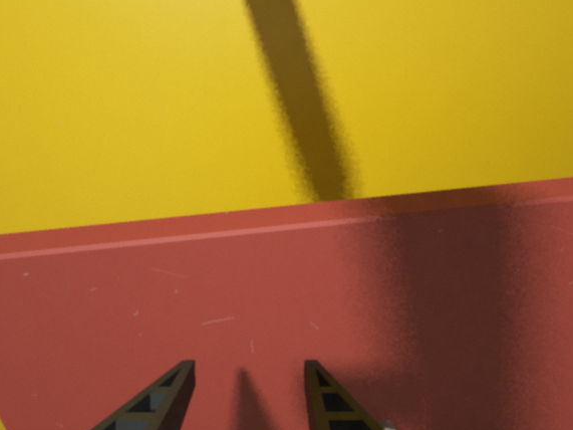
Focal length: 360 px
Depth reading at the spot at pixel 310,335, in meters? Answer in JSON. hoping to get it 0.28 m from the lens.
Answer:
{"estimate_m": 0.209}
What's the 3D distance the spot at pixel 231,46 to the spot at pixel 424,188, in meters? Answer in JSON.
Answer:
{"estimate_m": 0.587}
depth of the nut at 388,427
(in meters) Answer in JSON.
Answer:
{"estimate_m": 0.238}
